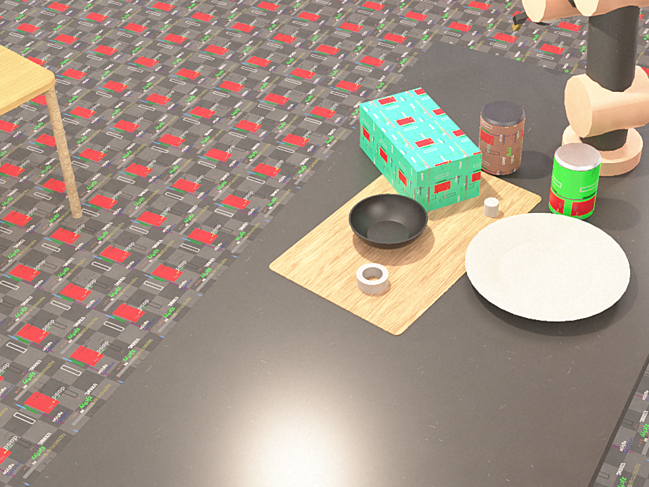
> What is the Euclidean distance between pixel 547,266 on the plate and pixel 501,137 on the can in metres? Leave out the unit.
0.26
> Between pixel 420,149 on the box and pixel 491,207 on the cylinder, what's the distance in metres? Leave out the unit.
0.15
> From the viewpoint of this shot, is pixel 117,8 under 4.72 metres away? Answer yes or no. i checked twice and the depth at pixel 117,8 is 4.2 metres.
Yes
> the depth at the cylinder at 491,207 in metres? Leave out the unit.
1.85
